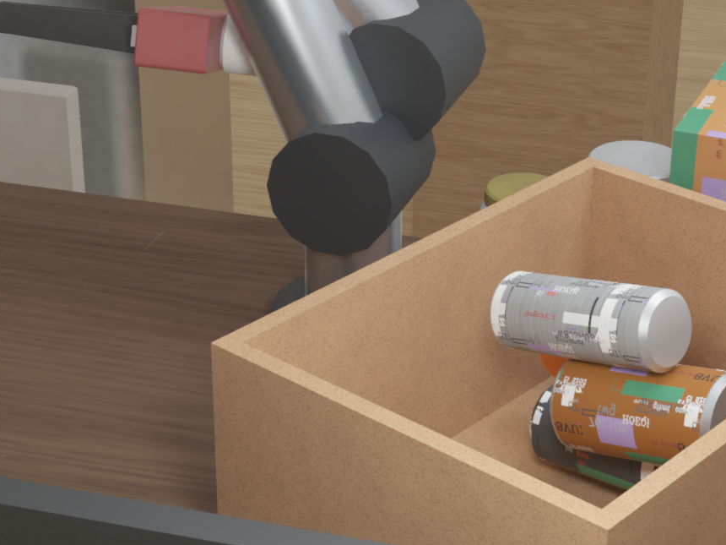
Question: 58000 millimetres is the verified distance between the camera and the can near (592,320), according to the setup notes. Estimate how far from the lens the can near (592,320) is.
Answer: About 1136 millimetres, going by the photo. Is 58000 millimetres a typo?

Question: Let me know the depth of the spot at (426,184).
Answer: It's about 3418 millimetres away.

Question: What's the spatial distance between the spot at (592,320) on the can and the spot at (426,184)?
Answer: Roughly 2291 millimetres.

